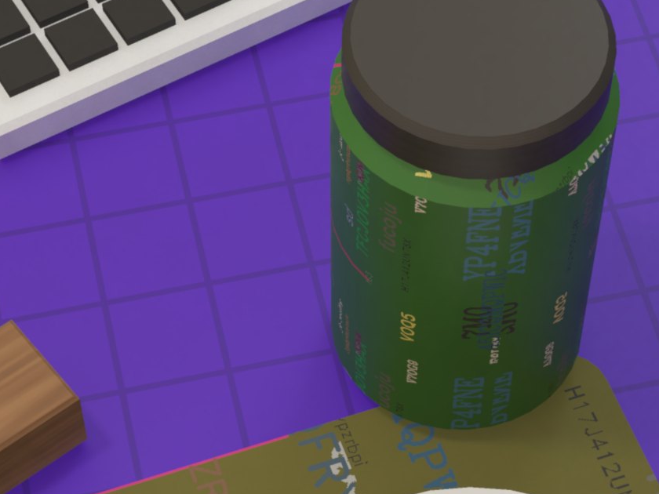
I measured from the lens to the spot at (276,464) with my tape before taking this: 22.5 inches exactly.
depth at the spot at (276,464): 22.5 inches
